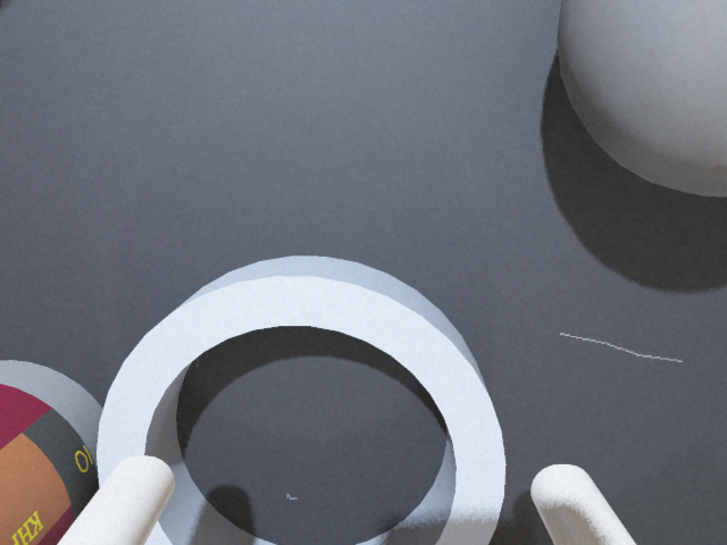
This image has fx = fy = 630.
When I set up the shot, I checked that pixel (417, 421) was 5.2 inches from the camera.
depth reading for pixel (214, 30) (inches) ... 4.6
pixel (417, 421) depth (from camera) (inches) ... 5.2
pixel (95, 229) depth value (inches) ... 5
